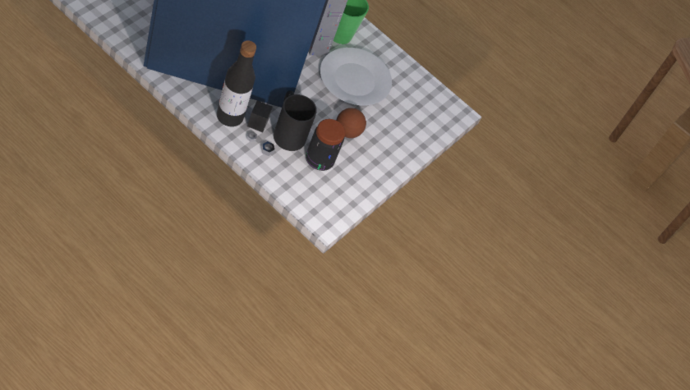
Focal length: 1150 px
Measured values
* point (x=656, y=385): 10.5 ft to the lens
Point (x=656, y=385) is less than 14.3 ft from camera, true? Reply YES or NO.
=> YES
